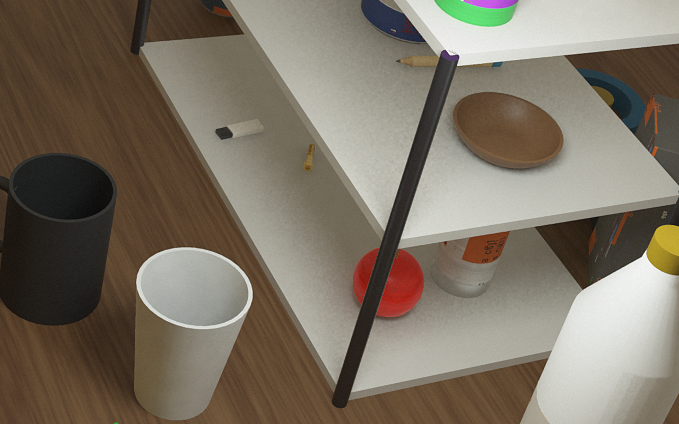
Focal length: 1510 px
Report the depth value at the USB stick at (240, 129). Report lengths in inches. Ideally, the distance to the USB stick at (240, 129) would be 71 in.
56
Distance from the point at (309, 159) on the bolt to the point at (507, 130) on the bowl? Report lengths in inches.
10
